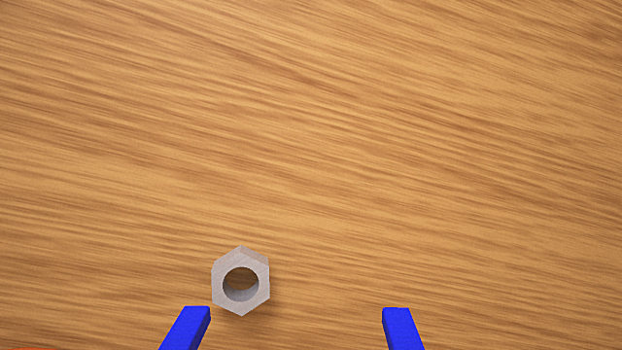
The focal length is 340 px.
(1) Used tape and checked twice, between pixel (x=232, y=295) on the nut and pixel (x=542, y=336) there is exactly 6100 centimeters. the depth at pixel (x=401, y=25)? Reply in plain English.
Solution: Its depth is about 21.7 centimeters.
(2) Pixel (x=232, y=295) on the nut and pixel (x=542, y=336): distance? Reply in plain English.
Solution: 6100 centimeters can't be right. It looks like about 22.5 centimeters.
